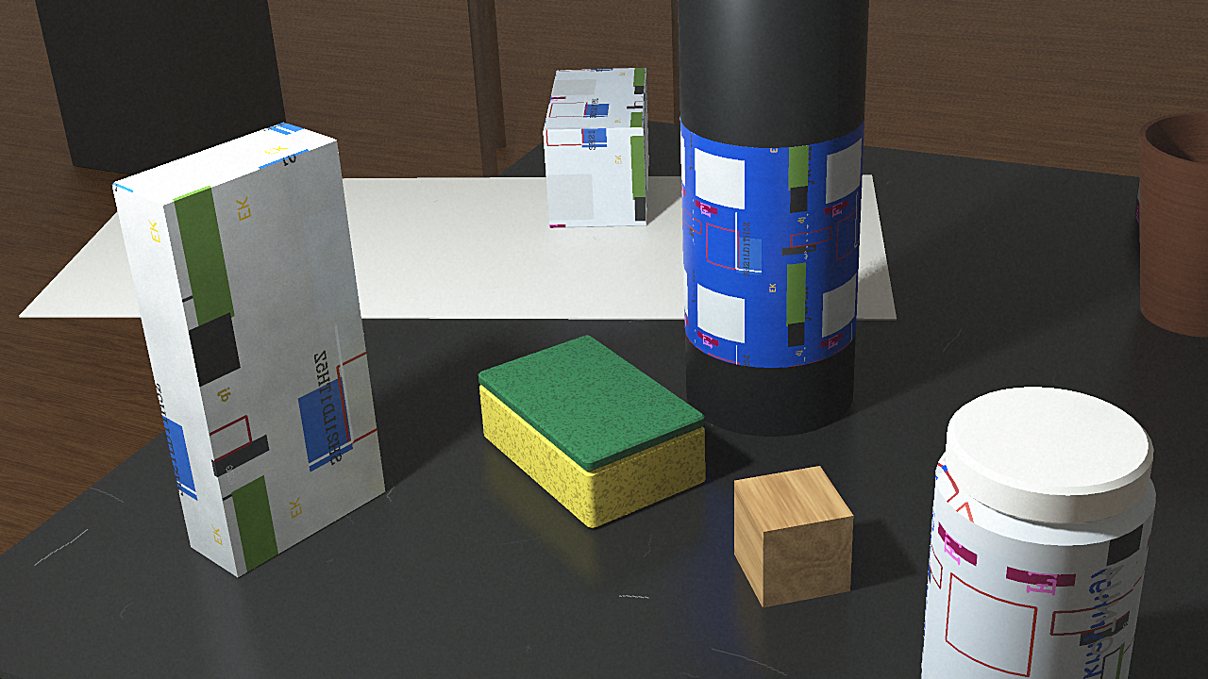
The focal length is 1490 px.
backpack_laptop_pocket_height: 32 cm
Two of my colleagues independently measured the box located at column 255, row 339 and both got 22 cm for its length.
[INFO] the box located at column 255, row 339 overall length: 22 cm
